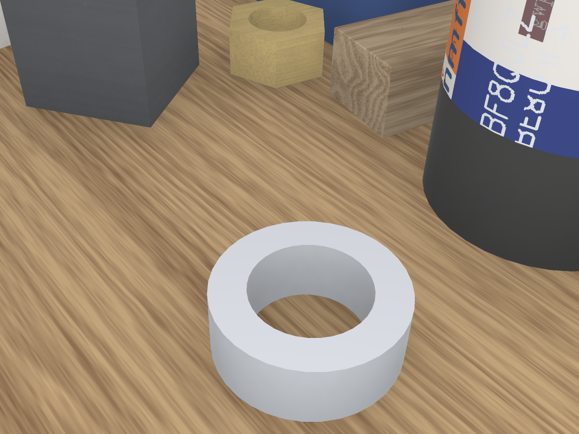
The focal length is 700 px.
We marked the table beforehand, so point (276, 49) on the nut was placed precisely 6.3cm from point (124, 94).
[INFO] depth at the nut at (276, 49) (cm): 27.7
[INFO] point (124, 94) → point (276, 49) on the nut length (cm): 6.3
